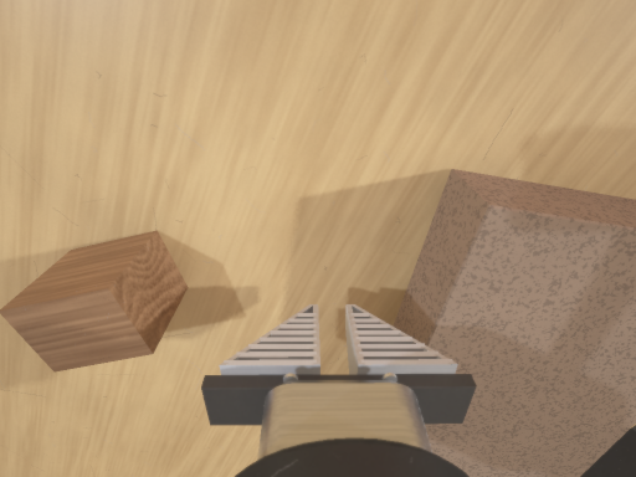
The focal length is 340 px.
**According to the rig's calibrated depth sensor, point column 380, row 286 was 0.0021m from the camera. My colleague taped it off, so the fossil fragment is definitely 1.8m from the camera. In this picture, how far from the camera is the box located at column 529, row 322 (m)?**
The depth is 0.154m.

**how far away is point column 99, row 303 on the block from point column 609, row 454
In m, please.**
1.436m or so.

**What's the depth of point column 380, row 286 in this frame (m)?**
Roughly 0.197m. The 0.0021m figure must have the wrong number or unit.

